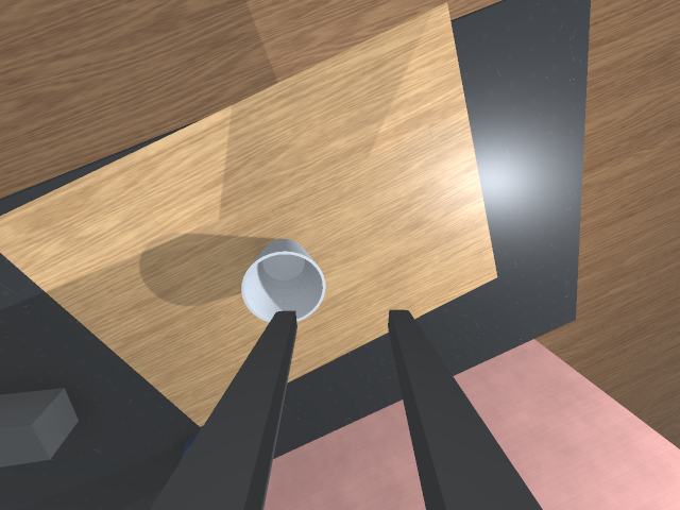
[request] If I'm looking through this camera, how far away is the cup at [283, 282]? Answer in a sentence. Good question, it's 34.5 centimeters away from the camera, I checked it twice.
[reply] Along the camera's viewing axis, the cup at [283, 282] is 34.5 centimeters out.
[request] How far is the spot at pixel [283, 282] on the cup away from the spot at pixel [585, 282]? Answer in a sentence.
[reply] Taking depth into account, the spot at pixel [283, 282] on the cup and the spot at pixel [585, 282] are 197.9 centimeters apart.
